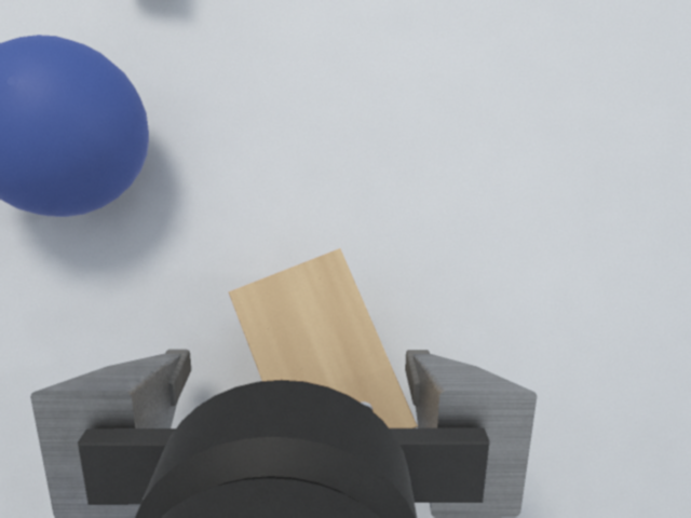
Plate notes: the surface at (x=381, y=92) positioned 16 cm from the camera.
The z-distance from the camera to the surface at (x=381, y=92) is 16 cm.
